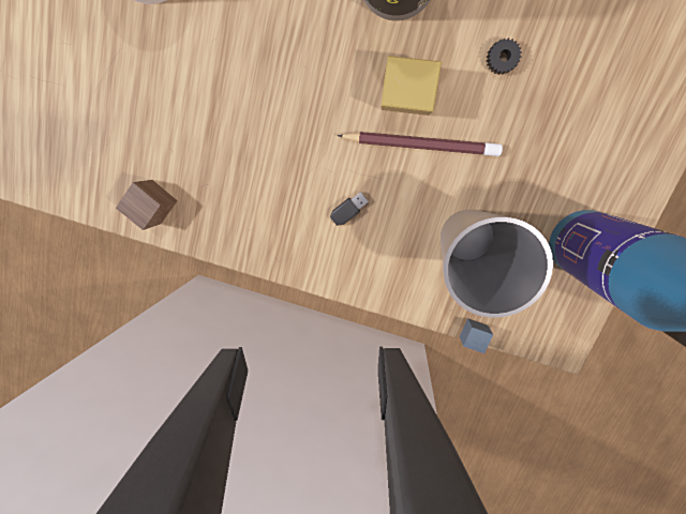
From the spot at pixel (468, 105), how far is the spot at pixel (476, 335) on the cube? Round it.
About 21 centimetres.
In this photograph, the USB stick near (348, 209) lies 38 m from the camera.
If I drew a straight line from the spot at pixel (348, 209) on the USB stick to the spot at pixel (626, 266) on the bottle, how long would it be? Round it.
About 22 centimetres.
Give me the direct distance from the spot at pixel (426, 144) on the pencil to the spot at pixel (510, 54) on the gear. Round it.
About 10 centimetres.
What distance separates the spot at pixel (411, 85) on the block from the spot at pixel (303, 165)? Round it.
About 12 centimetres.
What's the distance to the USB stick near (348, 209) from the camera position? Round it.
Roughly 38 centimetres. The 38 m figure must have the wrong number or unit.
